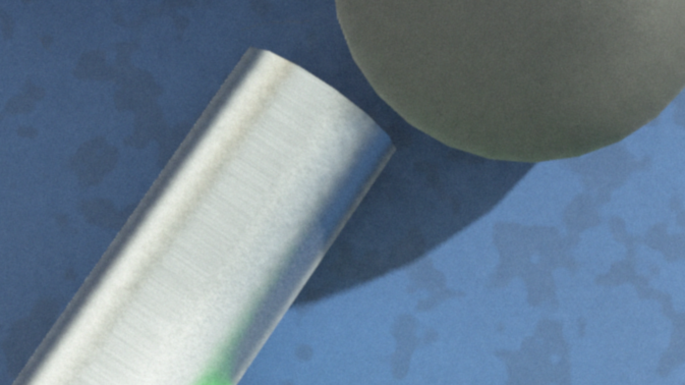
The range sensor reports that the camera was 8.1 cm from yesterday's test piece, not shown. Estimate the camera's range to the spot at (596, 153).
Looks like 31.2 cm.
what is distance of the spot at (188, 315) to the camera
Maybe 28.3 cm.
